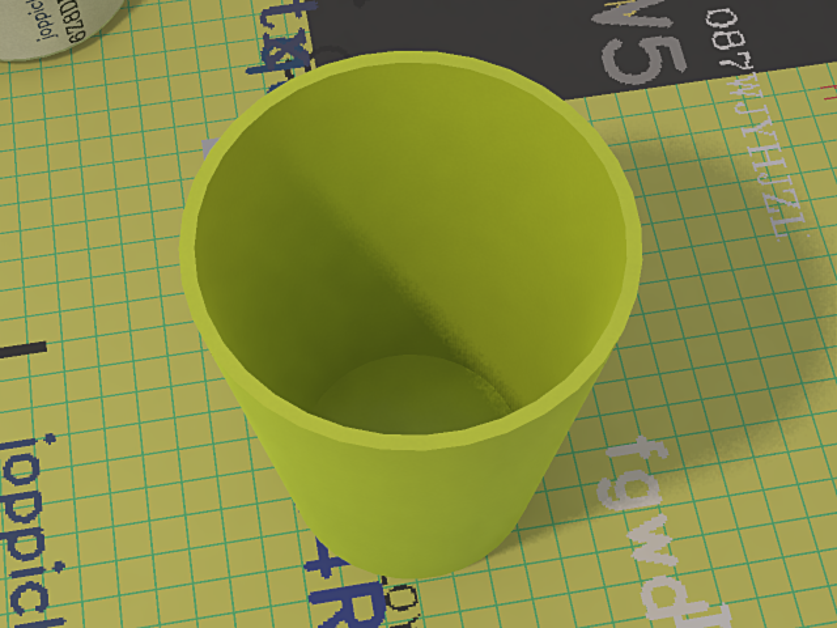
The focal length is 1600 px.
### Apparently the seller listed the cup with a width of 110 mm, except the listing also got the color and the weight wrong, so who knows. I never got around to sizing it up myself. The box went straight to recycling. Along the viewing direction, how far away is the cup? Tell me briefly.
I'd say 394 mm.

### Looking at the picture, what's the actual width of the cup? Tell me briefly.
I'd put it at 87 mm.

